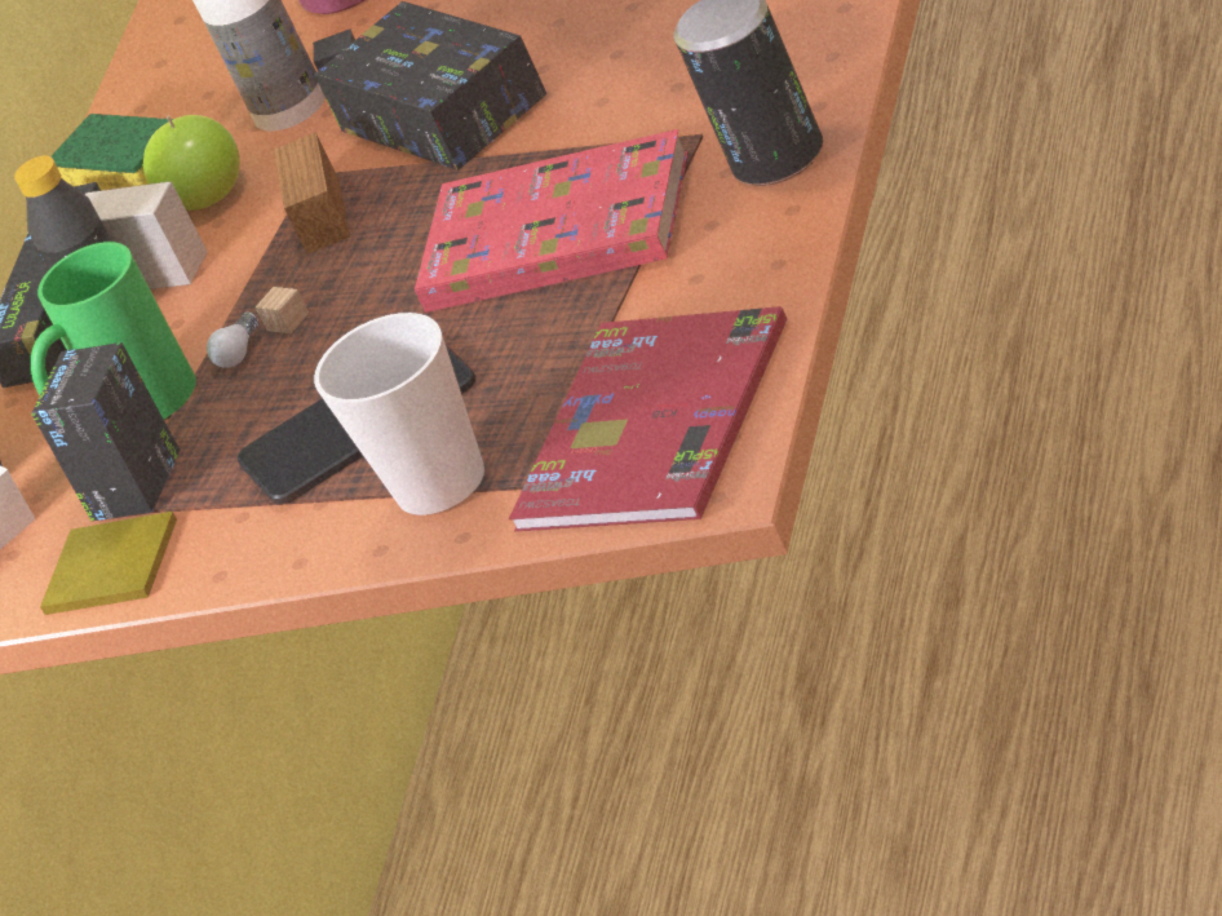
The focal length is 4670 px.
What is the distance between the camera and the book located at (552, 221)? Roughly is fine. about 3.2 metres
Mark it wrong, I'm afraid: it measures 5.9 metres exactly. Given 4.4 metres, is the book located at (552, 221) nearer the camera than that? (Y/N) N
